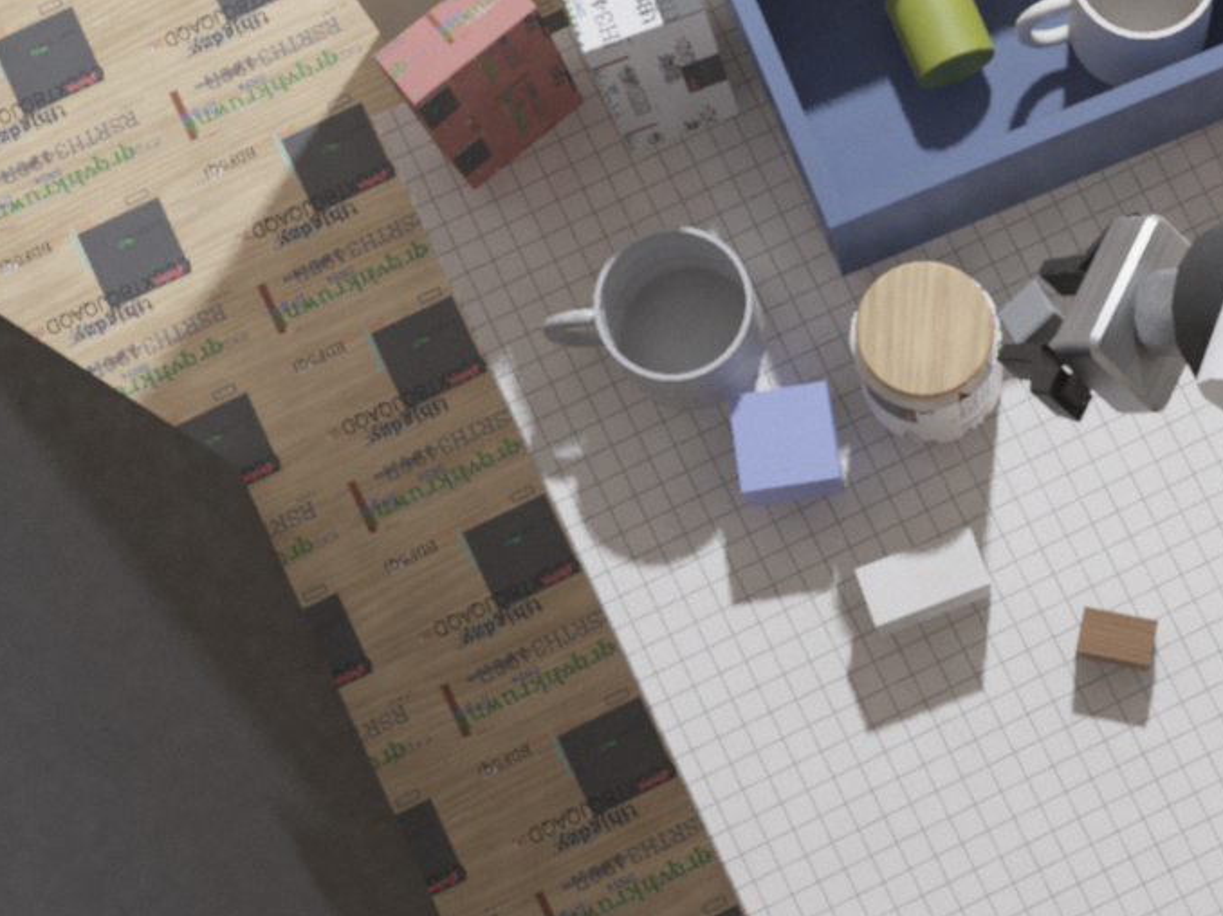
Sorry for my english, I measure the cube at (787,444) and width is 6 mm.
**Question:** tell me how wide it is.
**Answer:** About 6 cm, going by the photo. Is 6 mm a typo?

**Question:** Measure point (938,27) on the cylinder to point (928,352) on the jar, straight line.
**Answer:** approx. 23 cm

